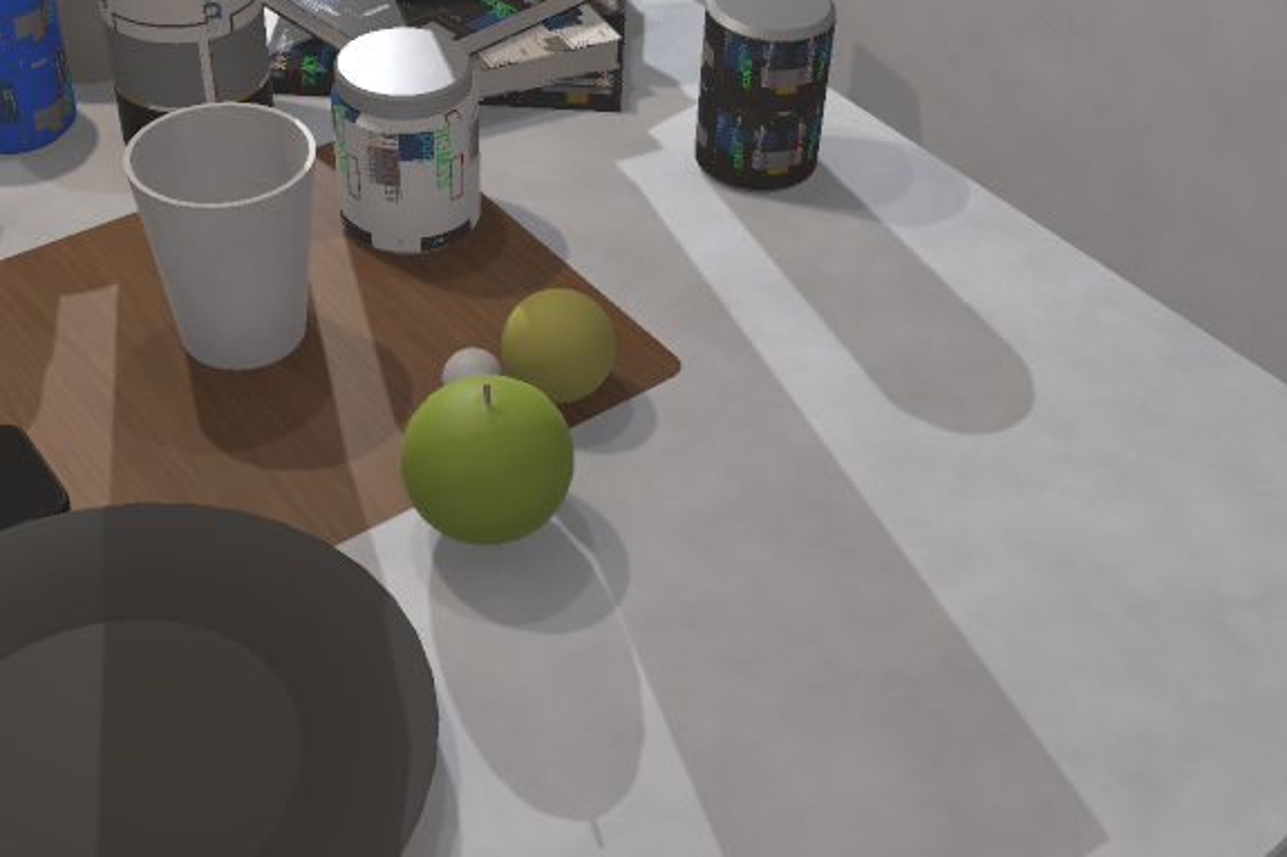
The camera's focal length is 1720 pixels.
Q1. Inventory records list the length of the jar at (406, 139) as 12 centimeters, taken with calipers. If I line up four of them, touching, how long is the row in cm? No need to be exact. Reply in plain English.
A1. That comes to 48 centimeters.

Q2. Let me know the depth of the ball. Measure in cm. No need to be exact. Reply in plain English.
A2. The ball sits 83 centimeters from the camera.

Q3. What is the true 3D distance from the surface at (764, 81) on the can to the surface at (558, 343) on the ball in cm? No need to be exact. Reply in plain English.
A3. The segment joining the surface at (764, 81) on the can and the surface at (558, 343) on the ball has a length of 23 centimeters.

